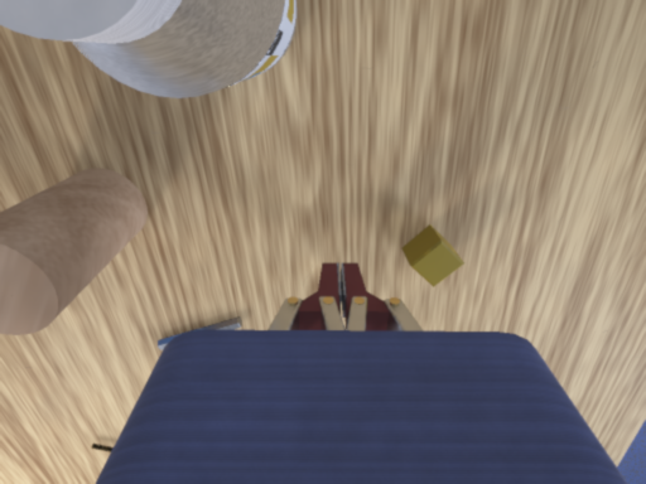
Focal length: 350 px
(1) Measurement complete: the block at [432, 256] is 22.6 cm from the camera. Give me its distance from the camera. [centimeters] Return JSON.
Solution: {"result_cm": 22.6}
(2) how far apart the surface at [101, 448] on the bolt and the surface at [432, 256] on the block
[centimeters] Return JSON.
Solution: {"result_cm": 36}
